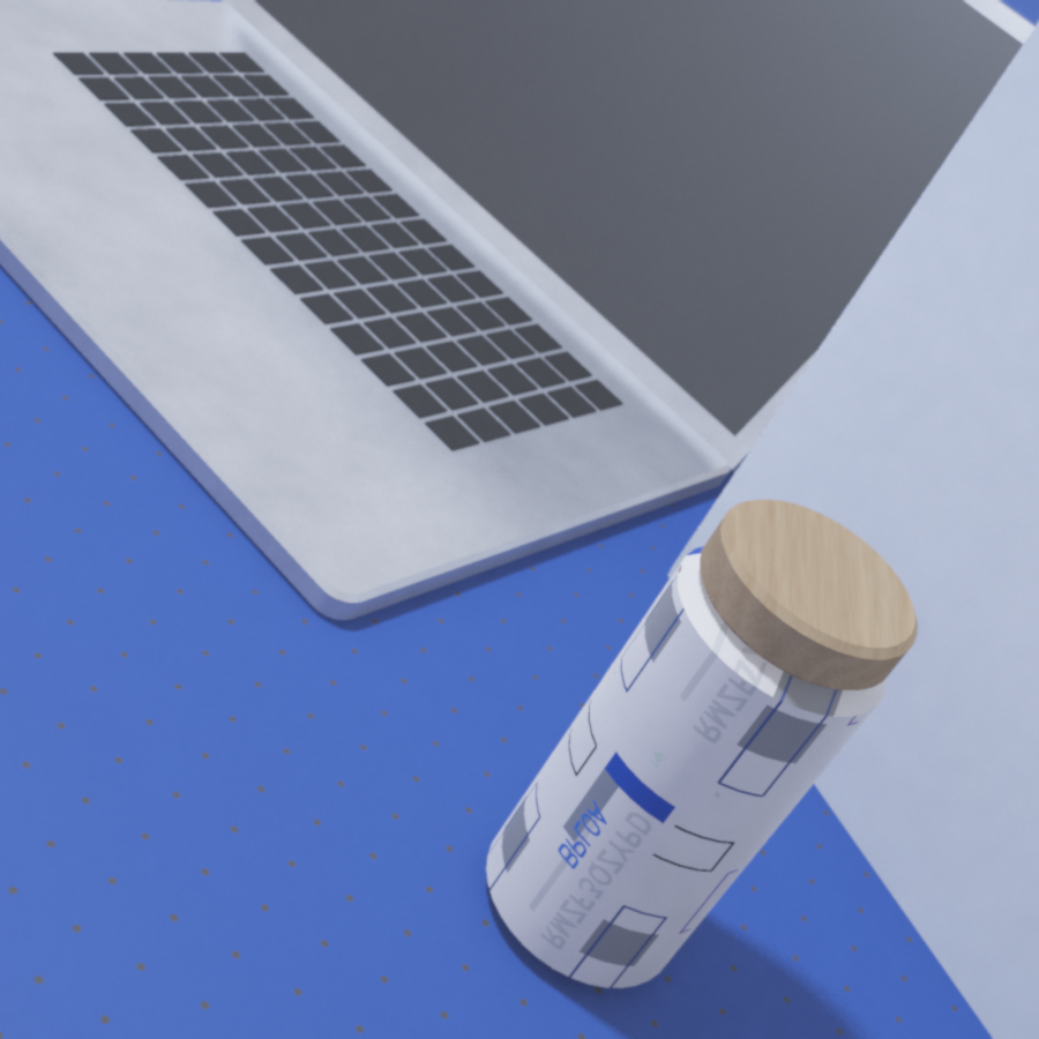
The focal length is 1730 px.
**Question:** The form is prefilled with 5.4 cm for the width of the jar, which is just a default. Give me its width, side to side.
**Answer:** around 5.9 cm

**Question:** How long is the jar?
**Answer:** around 14.6 cm

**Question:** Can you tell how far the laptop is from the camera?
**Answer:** around 76.3 cm

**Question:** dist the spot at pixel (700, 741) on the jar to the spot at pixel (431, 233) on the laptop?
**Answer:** around 38.9 cm

